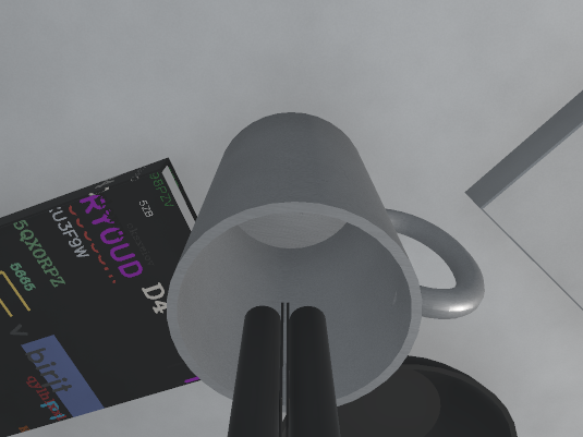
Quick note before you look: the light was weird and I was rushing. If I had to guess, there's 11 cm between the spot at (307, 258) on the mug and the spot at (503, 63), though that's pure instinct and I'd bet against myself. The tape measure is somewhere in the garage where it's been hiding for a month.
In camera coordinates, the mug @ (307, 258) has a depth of 23.3 cm.
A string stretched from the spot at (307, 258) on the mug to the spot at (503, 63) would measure 12.9 cm.
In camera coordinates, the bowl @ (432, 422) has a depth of 29.8 cm.
